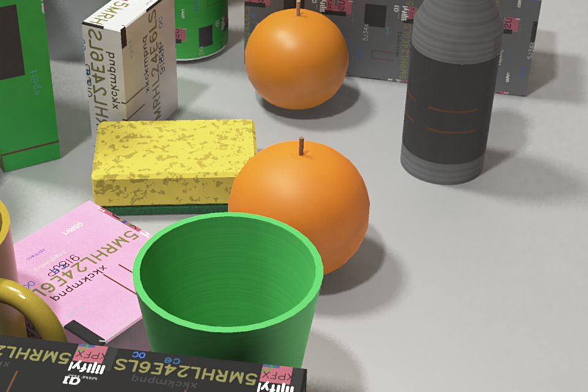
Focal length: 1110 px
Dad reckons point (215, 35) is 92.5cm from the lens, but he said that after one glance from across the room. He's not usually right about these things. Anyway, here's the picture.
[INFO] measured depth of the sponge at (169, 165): 62.6cm
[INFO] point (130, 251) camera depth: 55.3cm
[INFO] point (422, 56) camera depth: 62.7cm
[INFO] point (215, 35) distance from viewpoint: 77.8cm
